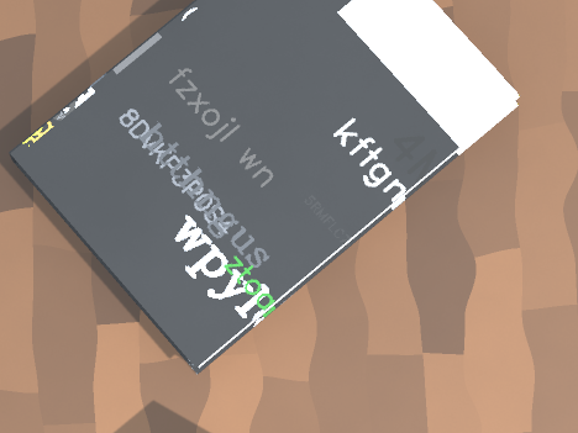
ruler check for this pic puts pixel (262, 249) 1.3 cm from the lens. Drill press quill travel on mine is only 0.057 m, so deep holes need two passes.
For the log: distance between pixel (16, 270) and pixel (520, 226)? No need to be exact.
About 0.2 m.

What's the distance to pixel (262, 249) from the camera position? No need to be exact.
Roughly 1.3 m. The 1.3 cm figure must have the wrong number or unit.

